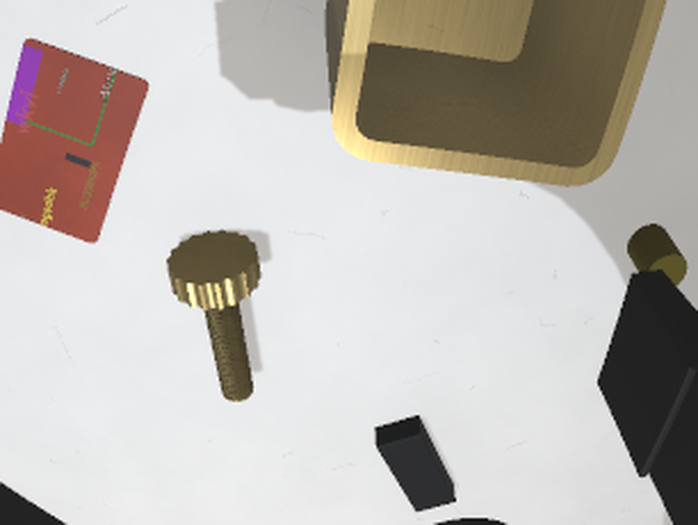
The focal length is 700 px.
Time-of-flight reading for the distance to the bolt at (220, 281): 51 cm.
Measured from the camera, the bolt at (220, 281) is 51 cm away.
